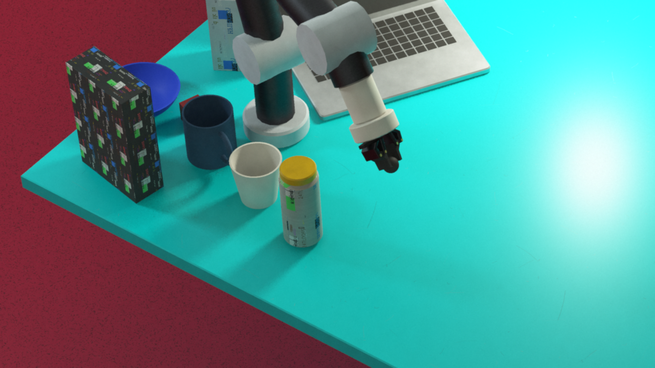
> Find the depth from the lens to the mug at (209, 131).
374 cm
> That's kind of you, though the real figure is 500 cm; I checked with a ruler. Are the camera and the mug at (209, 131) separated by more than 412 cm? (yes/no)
Yes
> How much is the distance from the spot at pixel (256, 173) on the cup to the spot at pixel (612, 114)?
83 cm
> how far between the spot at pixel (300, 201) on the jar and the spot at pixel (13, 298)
142 cm
